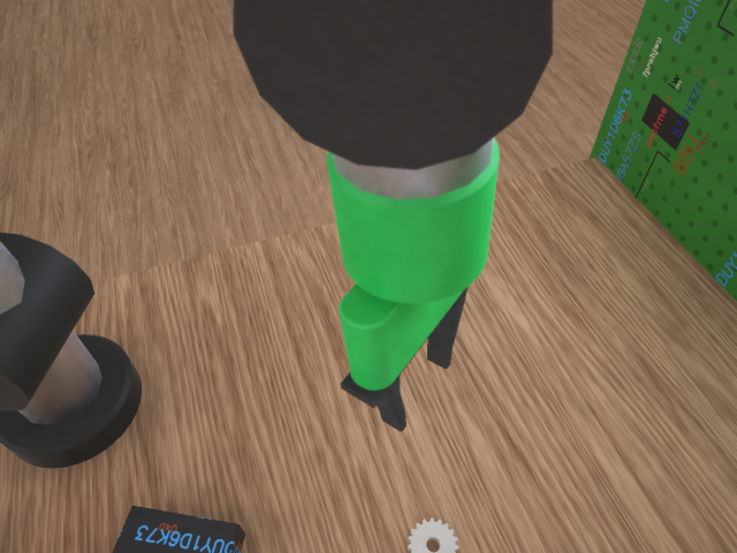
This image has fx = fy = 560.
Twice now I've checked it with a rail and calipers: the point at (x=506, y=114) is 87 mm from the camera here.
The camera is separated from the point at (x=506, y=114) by 87 mm.
